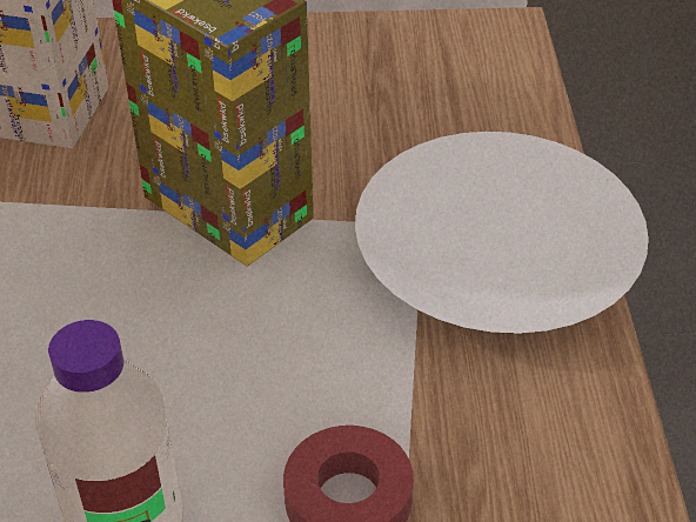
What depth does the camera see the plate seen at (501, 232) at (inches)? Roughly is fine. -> 31 in
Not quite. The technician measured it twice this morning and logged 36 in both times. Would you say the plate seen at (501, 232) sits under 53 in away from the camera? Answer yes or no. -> yes
